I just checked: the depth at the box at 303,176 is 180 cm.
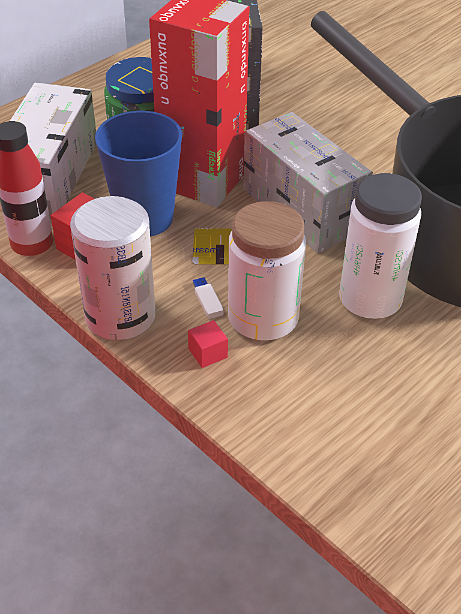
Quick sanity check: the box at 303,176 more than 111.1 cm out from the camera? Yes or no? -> Yes
